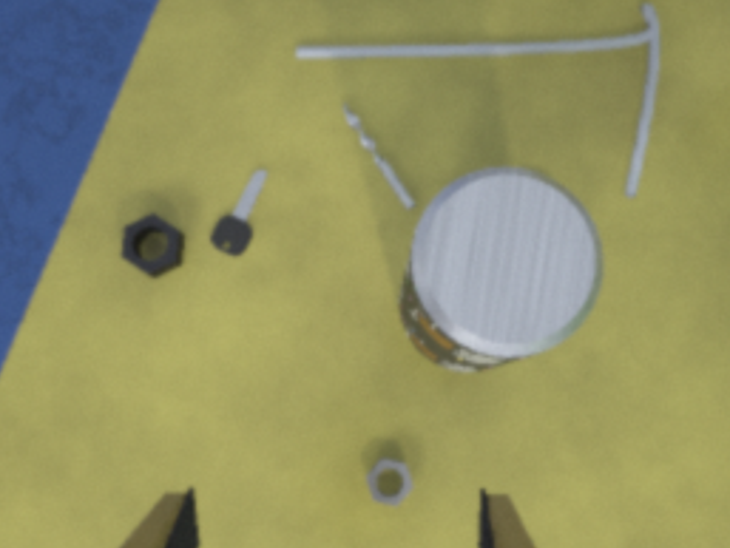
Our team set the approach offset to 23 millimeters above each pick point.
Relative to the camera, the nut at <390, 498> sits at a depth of 359 millimeters.
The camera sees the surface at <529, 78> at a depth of 403 millimeters.
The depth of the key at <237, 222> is 388 millimeters.
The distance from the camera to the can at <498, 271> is 263 millimeters.
